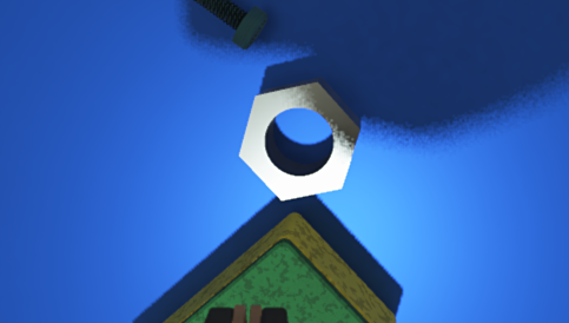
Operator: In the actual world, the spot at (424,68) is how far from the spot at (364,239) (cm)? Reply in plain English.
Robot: Straight-line distance, the spot at (424,68) to the spot at (364,239): 7.1 centimetres.
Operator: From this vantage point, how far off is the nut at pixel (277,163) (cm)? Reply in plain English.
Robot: The depth of the nut at pixel (277,163) is 21.6 centimetres.
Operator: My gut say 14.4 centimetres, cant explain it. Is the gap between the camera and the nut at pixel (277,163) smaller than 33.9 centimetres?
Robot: Yes.
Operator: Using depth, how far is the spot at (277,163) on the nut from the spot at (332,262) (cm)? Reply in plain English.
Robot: Between the spot at (277,163) on the nut and the spot at (332,262), the distance is 4.4 centimetres.
